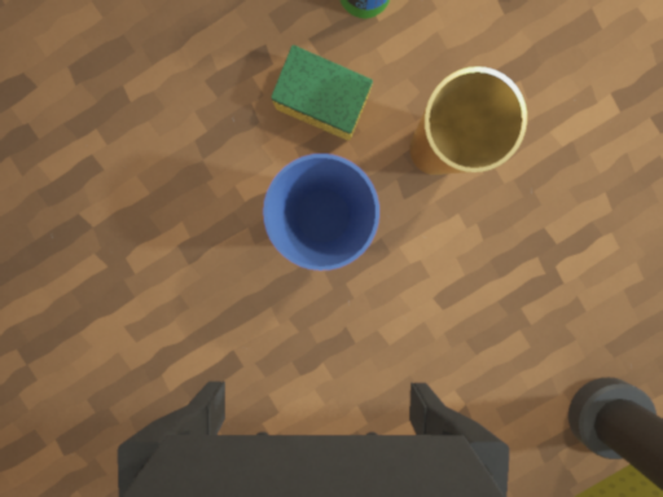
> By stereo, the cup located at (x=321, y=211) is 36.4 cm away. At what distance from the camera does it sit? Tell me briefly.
Depth: 36.4 cm.
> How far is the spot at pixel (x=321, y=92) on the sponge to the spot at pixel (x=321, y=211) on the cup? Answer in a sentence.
I get 12.1 cm.
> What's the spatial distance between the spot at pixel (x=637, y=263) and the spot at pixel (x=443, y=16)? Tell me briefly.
Straight line: 35.4 cm.
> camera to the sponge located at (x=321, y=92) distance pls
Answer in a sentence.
The depth is 32.8 cm.
